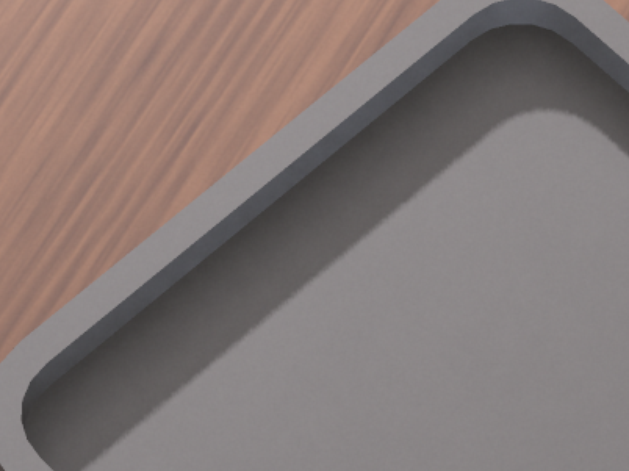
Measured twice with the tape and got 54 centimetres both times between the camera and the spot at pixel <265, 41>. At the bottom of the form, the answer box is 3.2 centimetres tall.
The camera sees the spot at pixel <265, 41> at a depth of 54 centimetres.
